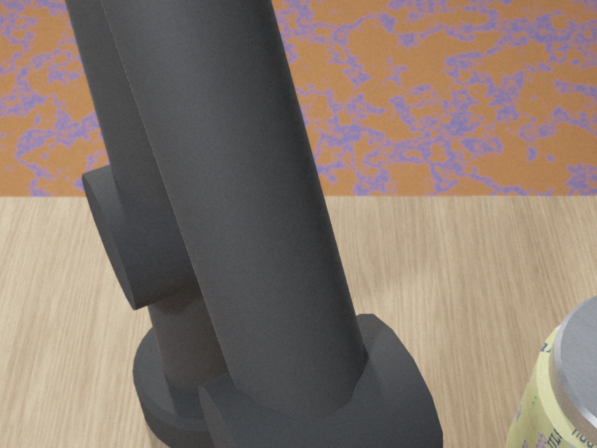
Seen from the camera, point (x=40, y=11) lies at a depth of 218 centimeters.
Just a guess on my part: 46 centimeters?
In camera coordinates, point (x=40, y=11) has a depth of 218 centimeters.
